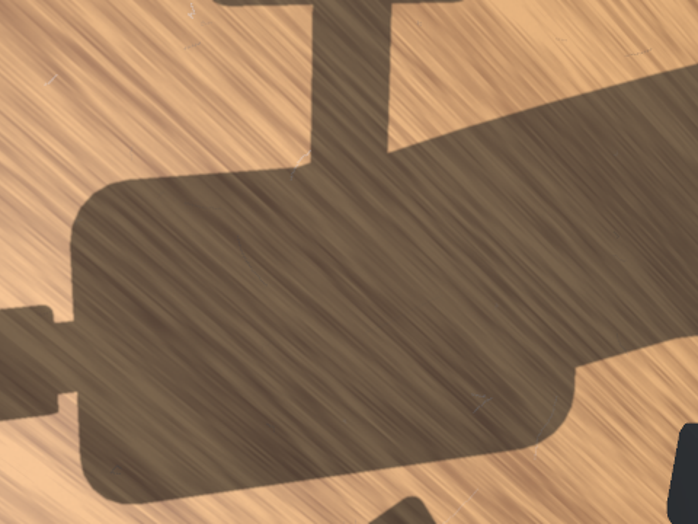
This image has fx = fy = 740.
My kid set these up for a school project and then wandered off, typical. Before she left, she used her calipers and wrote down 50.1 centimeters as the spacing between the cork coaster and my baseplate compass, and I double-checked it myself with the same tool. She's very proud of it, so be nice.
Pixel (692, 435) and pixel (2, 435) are 11.4 centimeters apart.
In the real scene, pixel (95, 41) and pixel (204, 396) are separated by 6.8 centimeters, point to point.
